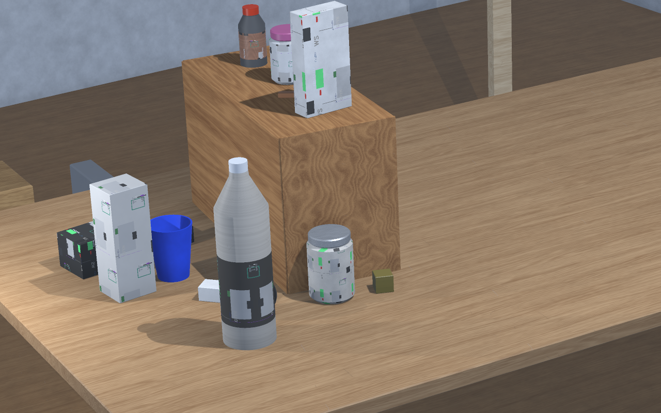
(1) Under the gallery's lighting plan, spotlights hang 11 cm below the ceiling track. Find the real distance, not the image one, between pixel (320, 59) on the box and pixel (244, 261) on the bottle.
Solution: 41 cm
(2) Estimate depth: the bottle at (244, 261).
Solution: 312 cm
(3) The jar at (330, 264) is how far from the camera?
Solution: 329 cm
